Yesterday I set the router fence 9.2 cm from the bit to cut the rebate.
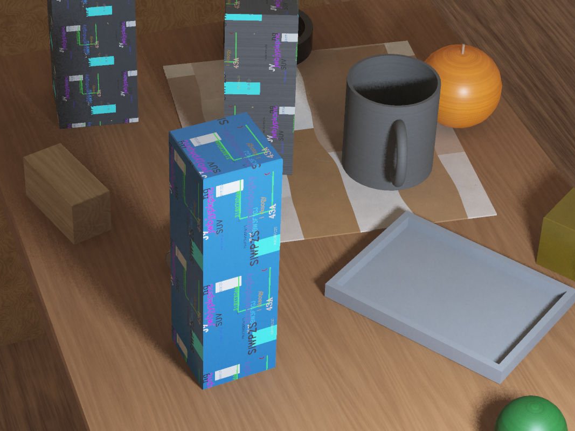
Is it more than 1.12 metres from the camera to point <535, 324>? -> yes
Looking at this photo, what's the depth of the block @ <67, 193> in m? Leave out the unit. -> 1.52
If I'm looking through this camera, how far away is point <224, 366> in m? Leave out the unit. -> 1.4
